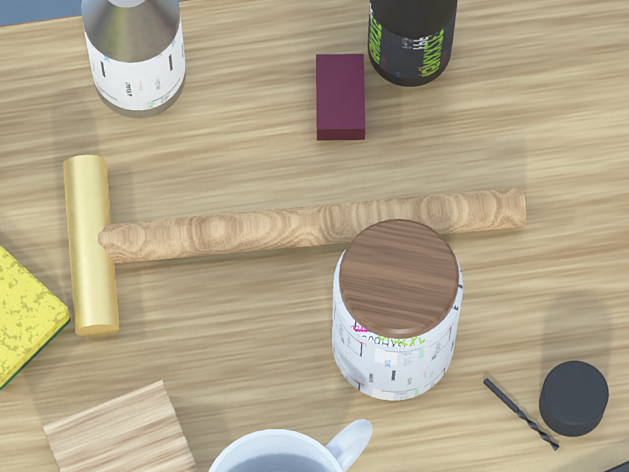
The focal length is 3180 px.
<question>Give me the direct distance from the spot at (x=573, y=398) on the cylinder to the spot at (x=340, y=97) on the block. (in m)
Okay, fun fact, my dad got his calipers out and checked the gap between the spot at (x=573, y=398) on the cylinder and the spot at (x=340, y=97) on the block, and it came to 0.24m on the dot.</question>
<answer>0.24m</answer>
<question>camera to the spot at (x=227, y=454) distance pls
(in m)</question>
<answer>approximately 1.82m</answer>
